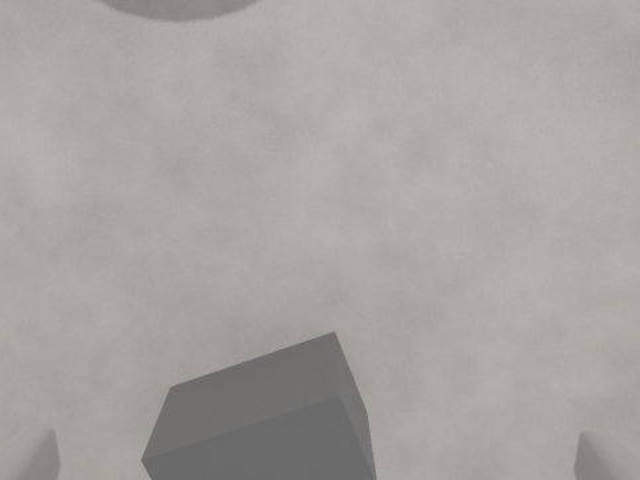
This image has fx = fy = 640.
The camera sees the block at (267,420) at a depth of 252 mm.
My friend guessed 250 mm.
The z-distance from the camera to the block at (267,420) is 252 mm.
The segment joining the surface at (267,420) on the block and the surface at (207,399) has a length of 45 mm.
